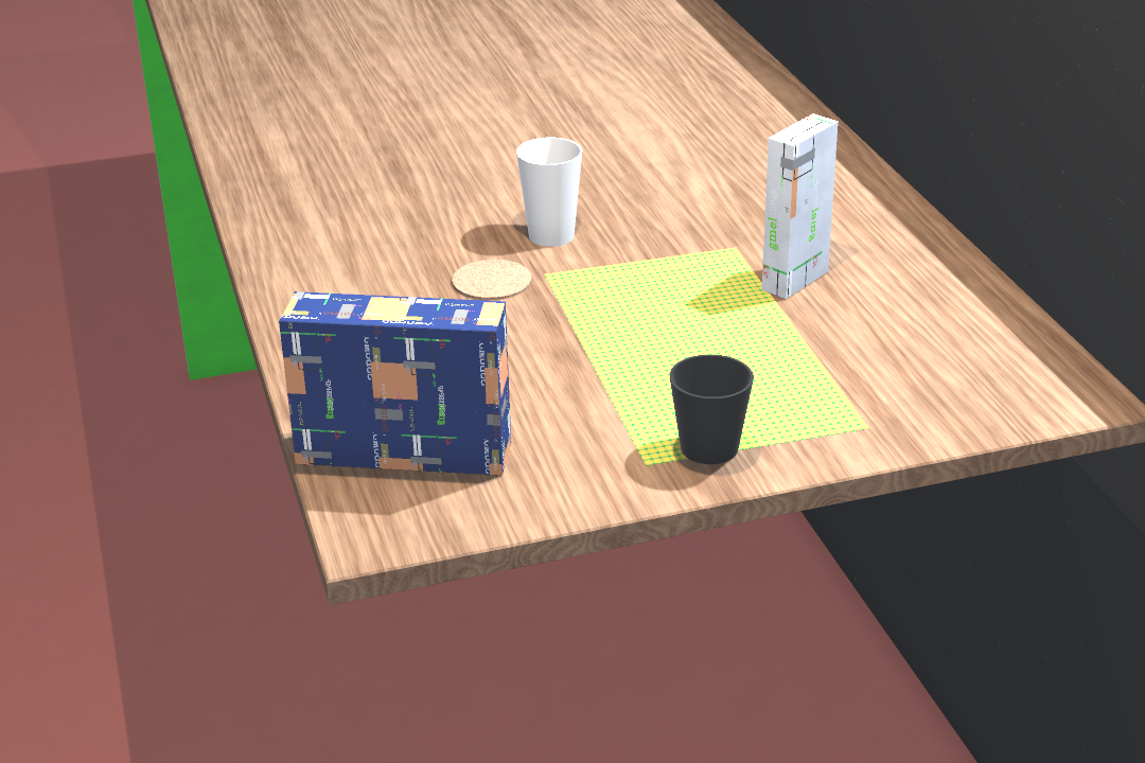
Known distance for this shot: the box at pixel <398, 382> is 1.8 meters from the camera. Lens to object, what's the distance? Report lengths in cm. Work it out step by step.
Distance from the camera ≈ 180.0 cm (your figure)
There's nothing to calculate: the depth is 180.0 cm.
